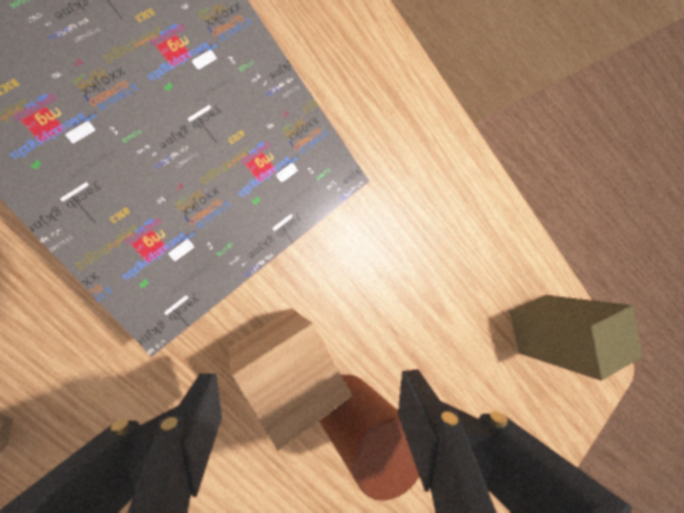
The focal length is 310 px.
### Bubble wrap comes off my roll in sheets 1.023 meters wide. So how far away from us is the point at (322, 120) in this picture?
0.141 meters

